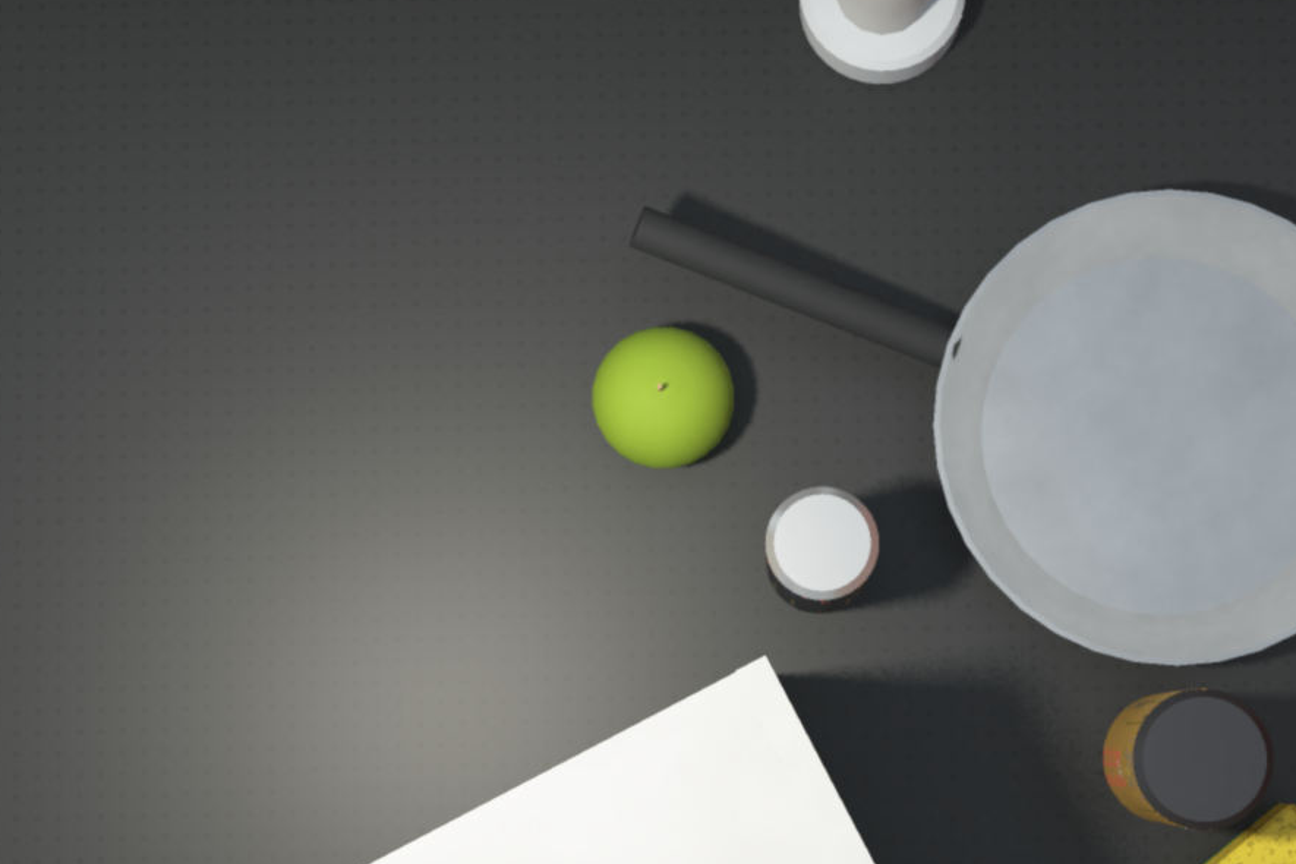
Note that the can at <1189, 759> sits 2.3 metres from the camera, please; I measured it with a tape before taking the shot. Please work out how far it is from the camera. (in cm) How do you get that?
Depth: about 230.0 cm, as given
Answer: 230.0 cm
